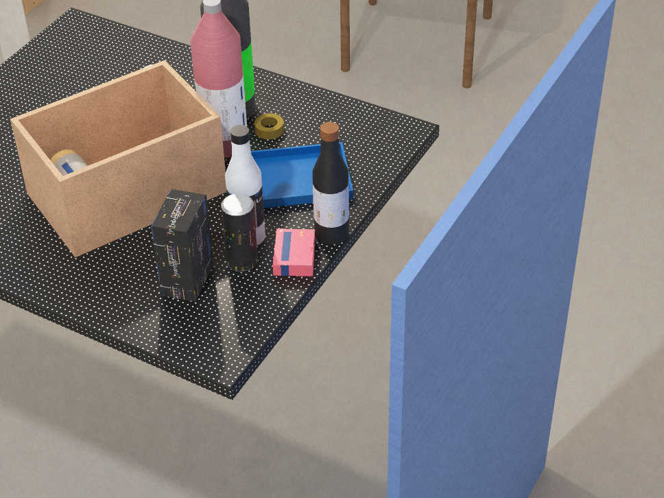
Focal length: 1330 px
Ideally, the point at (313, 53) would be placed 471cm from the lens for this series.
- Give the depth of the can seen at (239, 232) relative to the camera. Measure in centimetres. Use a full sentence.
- The depth of the can seen at (239, 232) is 216cm.
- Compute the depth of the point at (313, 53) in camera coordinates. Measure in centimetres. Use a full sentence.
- The depth of the point at (313, 53) is 418cm.
